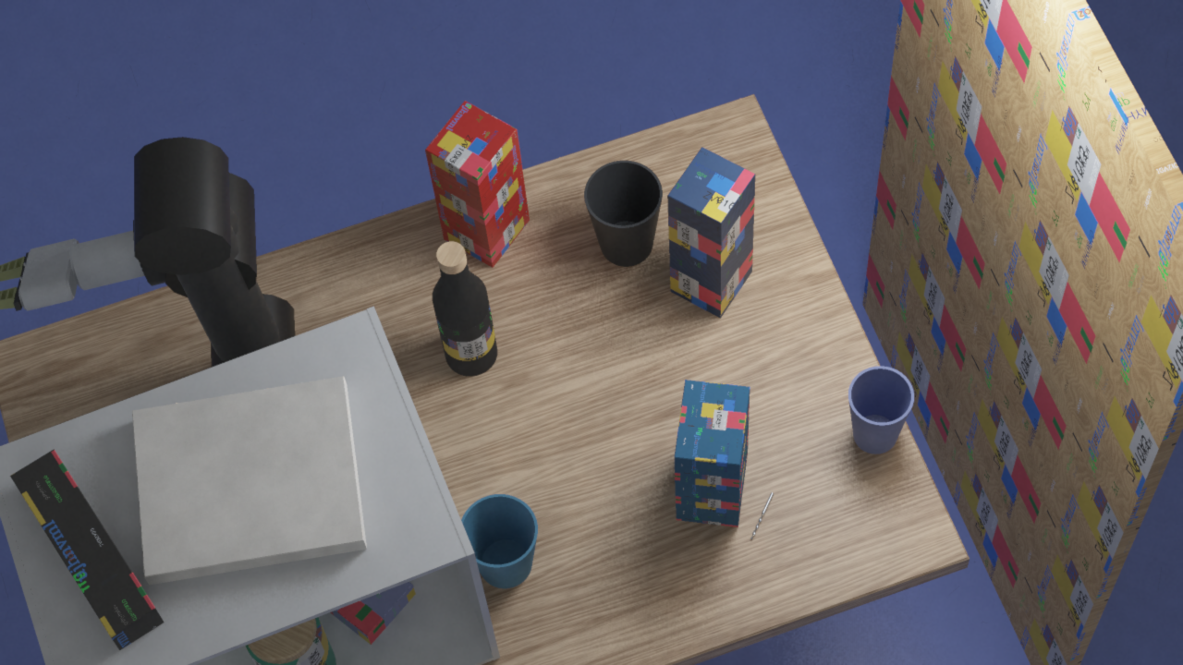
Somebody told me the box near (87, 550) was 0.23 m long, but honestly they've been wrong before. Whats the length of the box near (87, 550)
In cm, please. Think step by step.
Depth ≈ 217.3 cm
Edges: (32, 461), (141, 635)
Size in the image = √((141 − 32)² + (635 − 461)²) = 205 px
Focal length ≈ 2310 px
Actual size = depth × size in the image / focal length = 217.3 × 205 / 2310 = 19.3 cm
